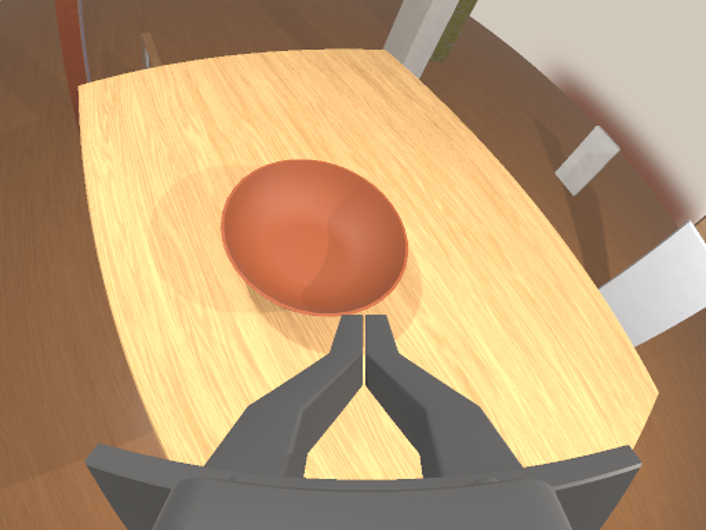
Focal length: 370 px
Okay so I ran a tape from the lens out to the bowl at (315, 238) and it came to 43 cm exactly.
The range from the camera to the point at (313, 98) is 59 cm.
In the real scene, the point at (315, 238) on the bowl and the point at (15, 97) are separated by 245 cm, point to point.
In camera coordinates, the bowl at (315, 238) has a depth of 43 cm.
